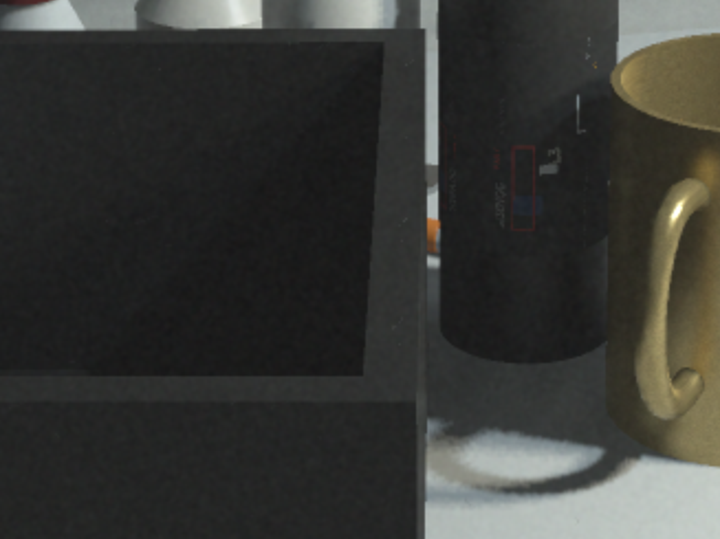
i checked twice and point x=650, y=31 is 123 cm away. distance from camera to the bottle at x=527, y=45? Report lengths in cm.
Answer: Around 88 cm.
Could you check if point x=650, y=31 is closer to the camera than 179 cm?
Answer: Yes.
